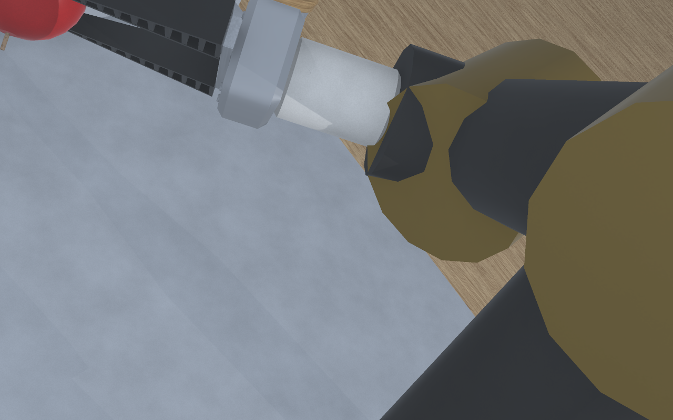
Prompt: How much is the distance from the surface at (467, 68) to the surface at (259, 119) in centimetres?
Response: 12.7 cm

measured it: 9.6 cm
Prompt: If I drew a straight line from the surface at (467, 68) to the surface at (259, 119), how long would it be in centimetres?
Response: 9.6 cm

